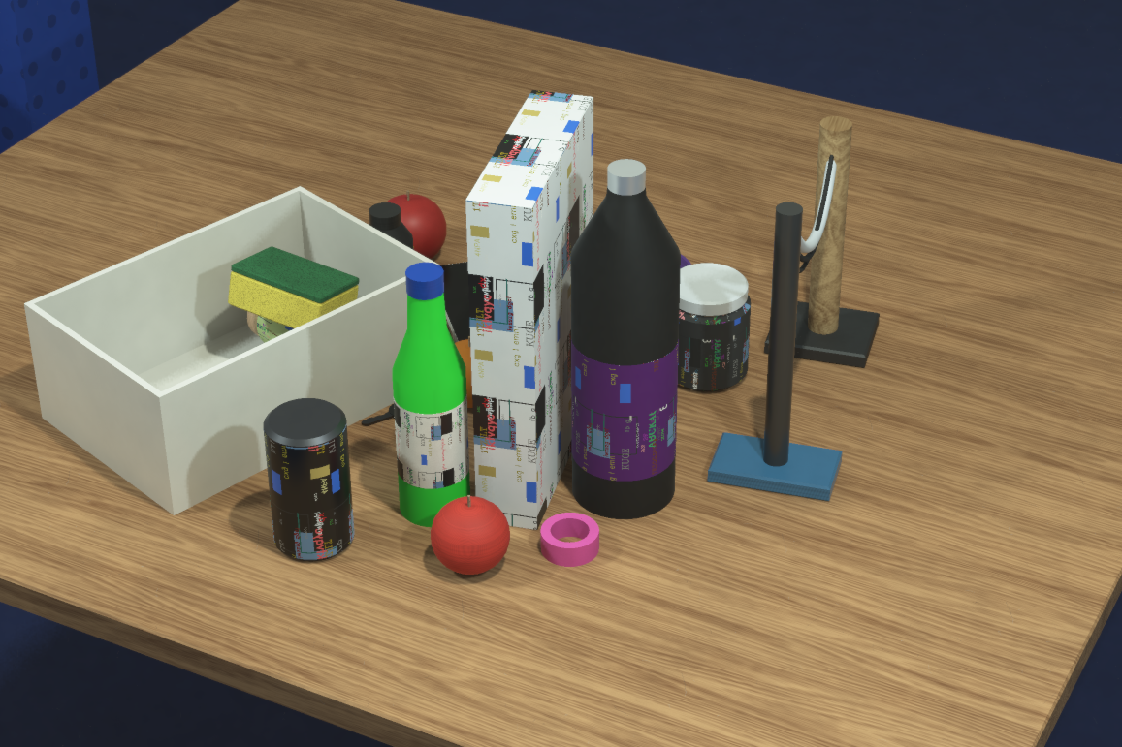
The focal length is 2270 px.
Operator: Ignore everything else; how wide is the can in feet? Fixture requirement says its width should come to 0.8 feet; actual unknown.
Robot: About 0.2 feet
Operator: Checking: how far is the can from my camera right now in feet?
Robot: About 5.9 feet
